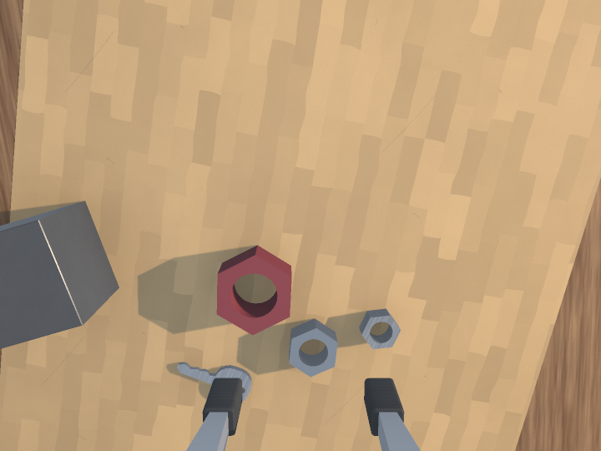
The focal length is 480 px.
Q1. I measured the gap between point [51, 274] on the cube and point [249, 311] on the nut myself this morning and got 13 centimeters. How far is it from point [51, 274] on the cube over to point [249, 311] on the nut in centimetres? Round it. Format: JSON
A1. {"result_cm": 13}

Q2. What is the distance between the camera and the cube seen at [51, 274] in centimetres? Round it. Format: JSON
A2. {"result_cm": 28}

